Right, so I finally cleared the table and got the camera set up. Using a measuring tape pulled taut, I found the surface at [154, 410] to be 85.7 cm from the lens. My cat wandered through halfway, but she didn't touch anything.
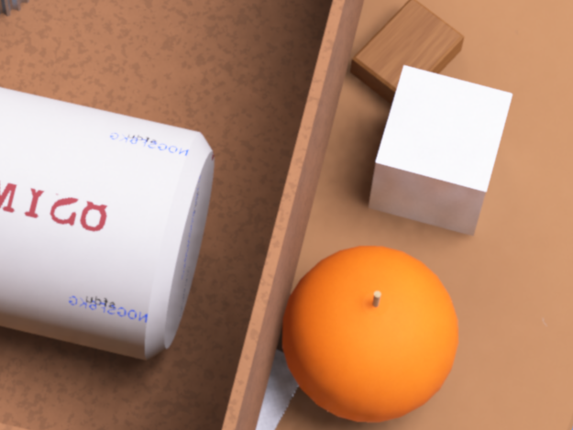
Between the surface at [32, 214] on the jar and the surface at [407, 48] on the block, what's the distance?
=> It comes to 19.7 cm.
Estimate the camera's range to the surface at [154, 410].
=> It's 85.7 cm away.
